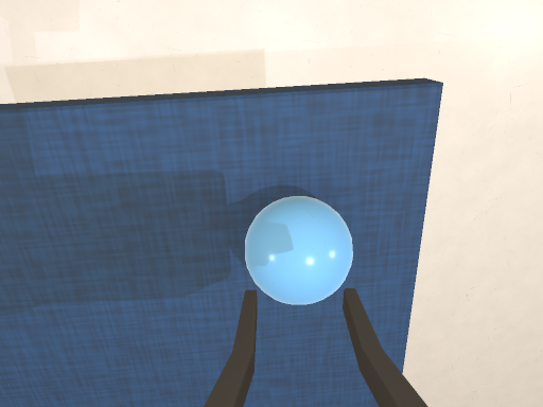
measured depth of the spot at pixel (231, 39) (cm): 84.3
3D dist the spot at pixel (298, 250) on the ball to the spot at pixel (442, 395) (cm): 154.9
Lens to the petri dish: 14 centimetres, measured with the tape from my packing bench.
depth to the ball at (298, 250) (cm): 19.6
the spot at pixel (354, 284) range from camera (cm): 28.5
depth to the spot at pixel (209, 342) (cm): 30
